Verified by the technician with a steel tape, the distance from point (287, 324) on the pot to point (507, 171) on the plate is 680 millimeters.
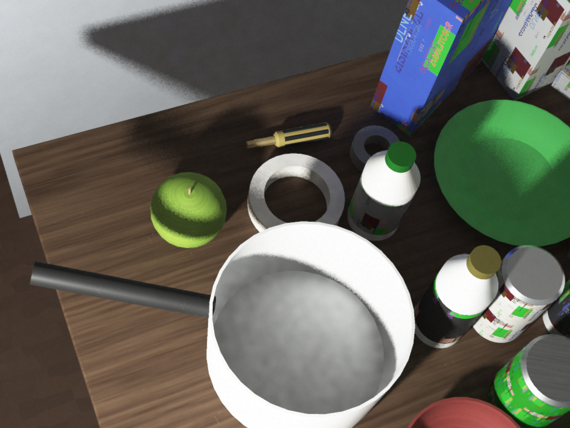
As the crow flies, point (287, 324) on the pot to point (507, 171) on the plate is 680 millimeters.
